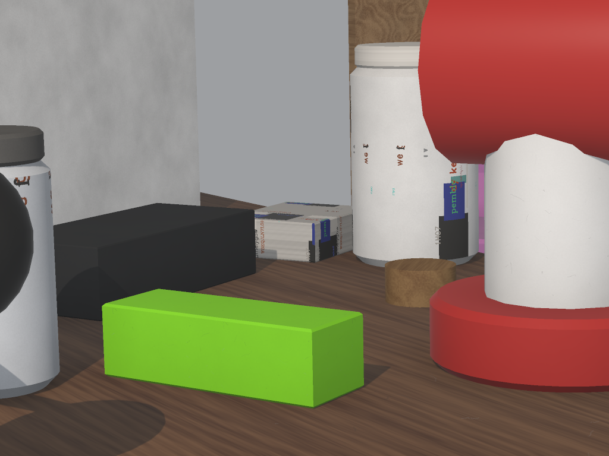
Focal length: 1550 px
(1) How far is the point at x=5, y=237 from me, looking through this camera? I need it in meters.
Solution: 0.542m
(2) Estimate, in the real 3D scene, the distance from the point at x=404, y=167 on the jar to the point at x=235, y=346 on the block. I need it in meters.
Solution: 0.335m
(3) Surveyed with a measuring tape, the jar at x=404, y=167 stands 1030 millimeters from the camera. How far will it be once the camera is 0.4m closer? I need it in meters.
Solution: 0.63m
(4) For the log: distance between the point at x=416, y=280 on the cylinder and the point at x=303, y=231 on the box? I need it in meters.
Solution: 0.173m
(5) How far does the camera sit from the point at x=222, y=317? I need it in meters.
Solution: 0.728m
